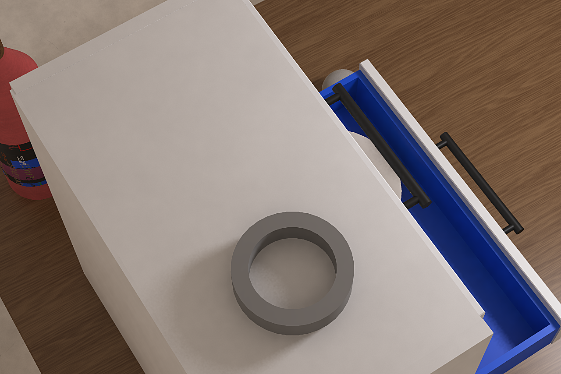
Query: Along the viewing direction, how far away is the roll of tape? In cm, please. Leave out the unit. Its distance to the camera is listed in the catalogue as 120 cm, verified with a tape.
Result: 120
